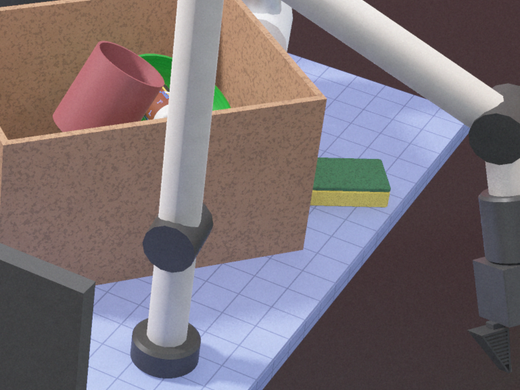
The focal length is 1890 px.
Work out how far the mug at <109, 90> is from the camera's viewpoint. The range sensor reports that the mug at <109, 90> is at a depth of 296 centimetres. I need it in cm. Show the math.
Depth = 296.0 cm, as given
So the depth is 296.0 cm.
